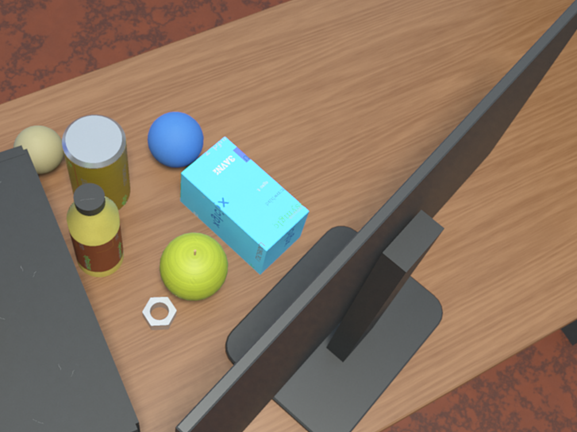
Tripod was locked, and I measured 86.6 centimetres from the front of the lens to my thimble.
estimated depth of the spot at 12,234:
76.5 centimetres
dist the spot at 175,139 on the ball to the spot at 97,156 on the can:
11.6 centimetres
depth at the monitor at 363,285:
73.8 centimetres
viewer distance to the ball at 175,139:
94.2 centimetres
